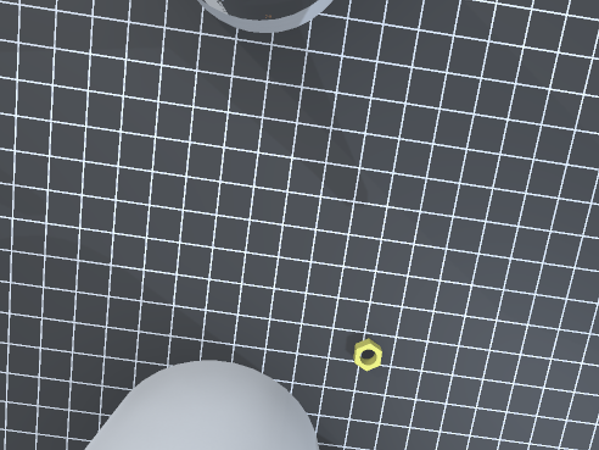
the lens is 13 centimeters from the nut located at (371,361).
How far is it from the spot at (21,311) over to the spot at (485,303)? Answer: It comes to 13.4 centimeters.
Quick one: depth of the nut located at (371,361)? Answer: That's 13 centimeters.
